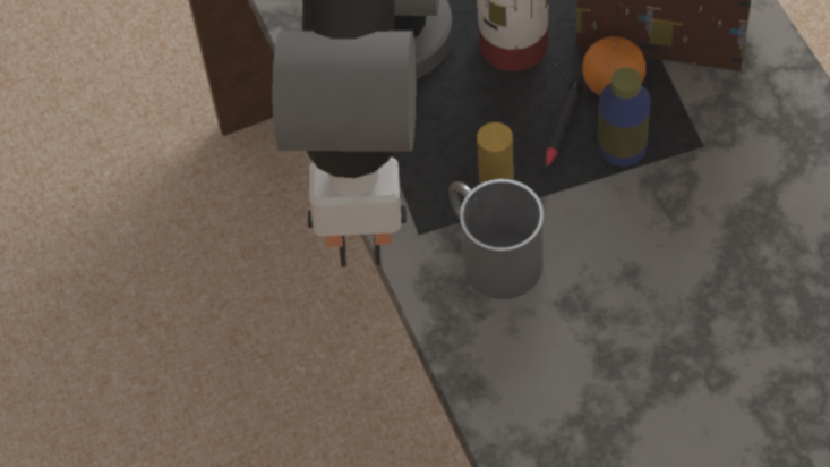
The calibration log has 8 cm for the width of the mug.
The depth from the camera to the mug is 204 cm.
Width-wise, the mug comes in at 8 cm.
